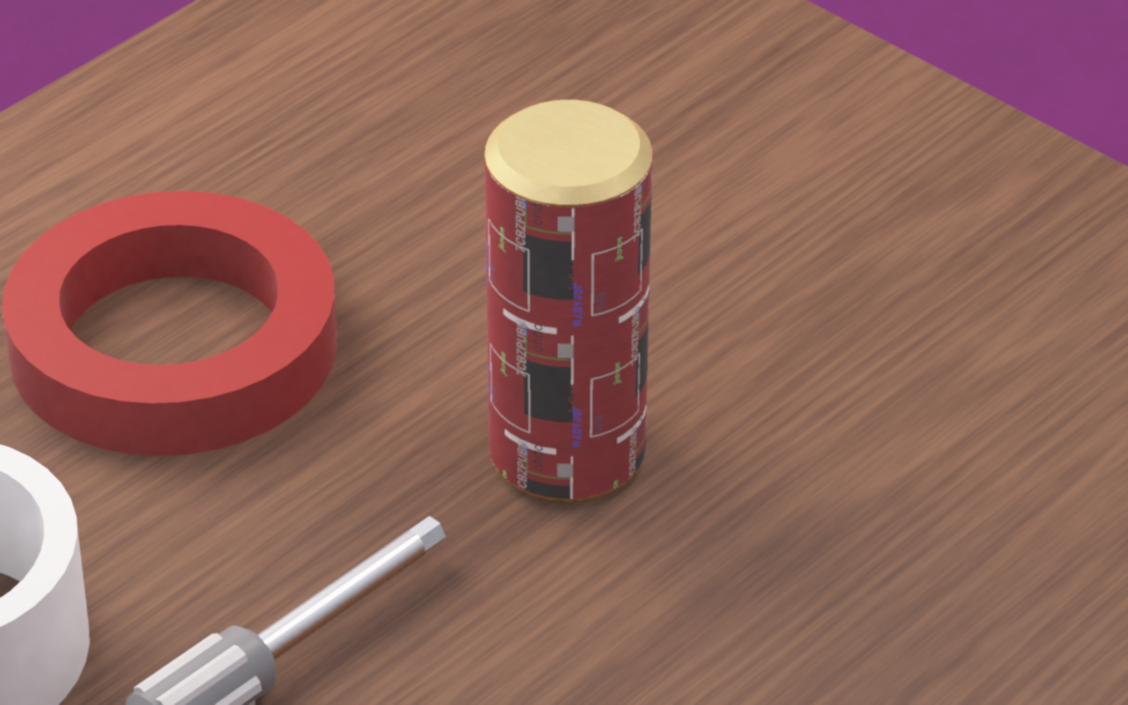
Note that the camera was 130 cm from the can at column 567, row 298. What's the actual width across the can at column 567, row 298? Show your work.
Distance = 130.0 cm (your figure)
Edge pixels: (486, 300), (649, 300)
Apparent size = 649 - 486 = 163 px
Focal length ≈ 3650 px
Real size = distance · apparent size / focal length = 130.0 · 163 / 3650 = 5.8 cm
